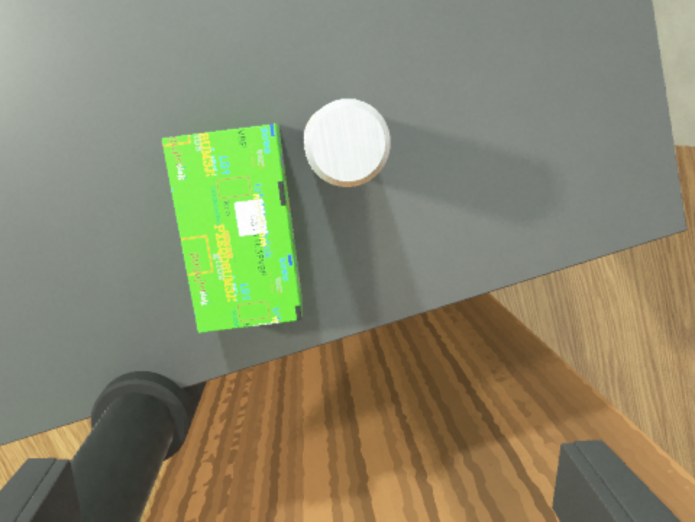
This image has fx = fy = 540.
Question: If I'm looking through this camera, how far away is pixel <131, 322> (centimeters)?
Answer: Approximately 48.2 centimetres.

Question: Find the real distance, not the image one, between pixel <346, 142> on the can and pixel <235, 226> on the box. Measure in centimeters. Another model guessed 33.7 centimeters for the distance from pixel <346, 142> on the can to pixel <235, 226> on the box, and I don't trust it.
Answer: Approximately 12.6 centimetres.

